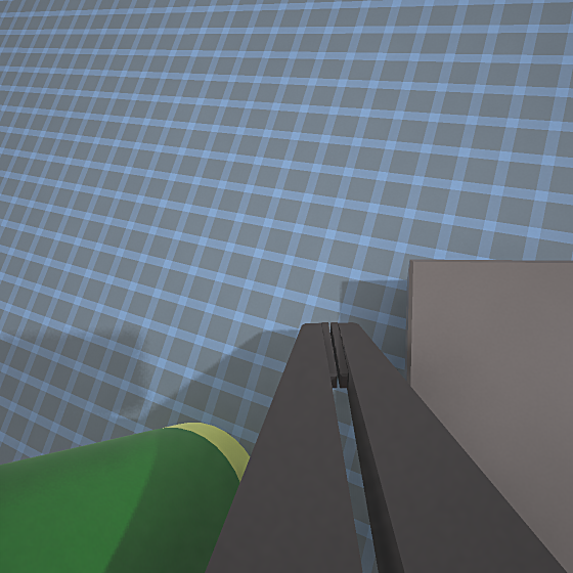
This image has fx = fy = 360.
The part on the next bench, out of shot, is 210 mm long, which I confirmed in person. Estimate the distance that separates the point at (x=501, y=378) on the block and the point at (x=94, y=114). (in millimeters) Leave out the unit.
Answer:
217
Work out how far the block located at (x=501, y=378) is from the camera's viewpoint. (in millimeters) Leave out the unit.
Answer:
91
